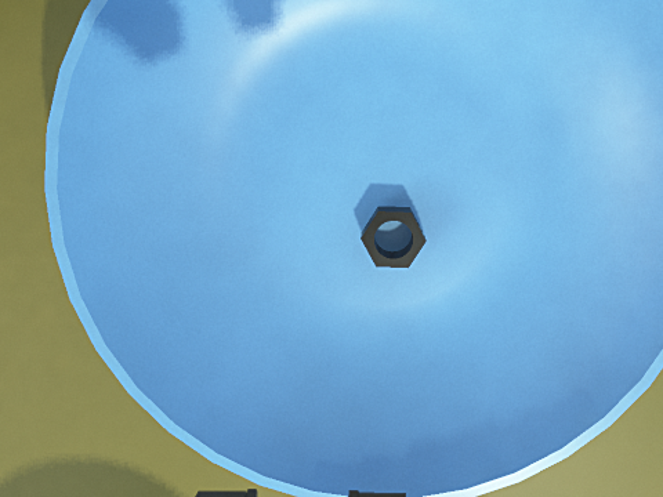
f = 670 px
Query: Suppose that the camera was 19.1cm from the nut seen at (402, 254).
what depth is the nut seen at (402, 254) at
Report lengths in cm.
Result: 19.1cm
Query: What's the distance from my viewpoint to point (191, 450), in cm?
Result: About 22.2cm
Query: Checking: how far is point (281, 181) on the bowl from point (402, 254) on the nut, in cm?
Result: About 4.1cm
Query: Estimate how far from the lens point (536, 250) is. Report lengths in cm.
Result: About 19.3cm
